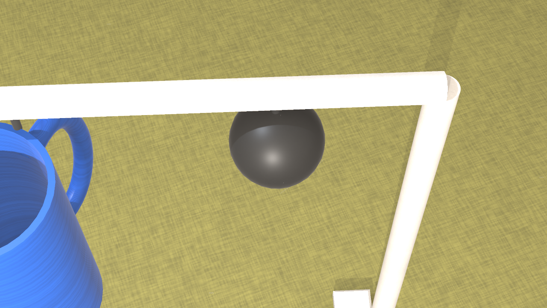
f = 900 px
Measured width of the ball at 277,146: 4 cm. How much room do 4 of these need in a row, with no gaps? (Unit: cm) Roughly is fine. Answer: 16 cm.
